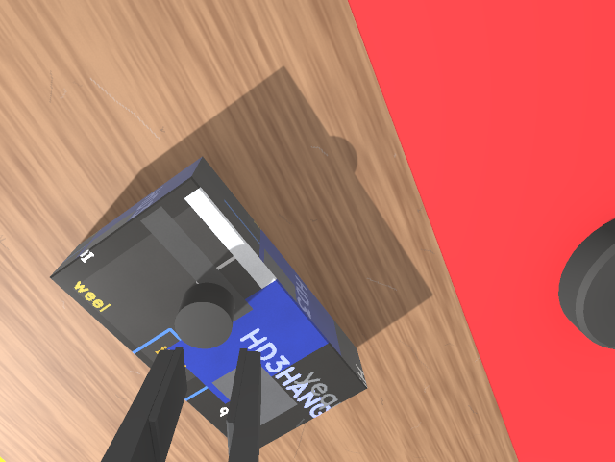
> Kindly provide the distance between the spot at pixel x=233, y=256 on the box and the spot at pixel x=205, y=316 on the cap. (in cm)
Approximately 3.1 centimetres.
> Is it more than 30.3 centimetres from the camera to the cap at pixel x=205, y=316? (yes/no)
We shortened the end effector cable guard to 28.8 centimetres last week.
No.
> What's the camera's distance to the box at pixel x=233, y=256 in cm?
Estimated at 21.4 centimetres.
